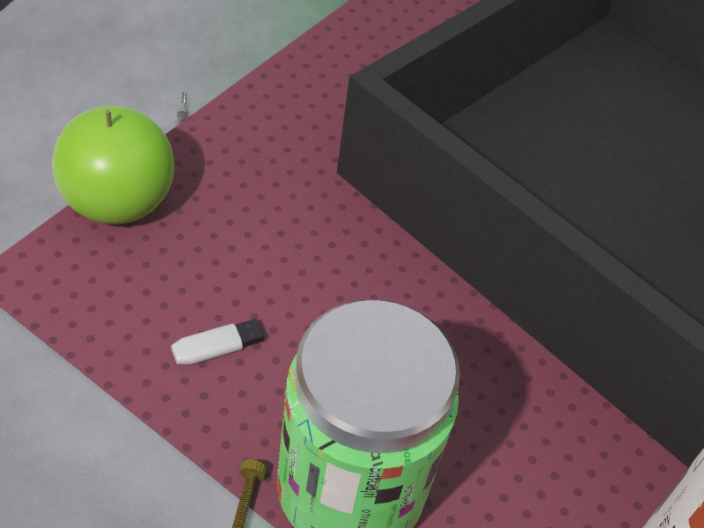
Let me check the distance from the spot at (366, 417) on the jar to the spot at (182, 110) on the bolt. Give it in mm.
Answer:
approx. 296 mm
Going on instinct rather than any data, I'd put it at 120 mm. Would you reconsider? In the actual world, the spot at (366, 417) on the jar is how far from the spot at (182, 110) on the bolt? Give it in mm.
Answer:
approx. 296 mm
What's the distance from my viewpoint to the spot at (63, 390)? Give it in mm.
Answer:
approx. 506 mm
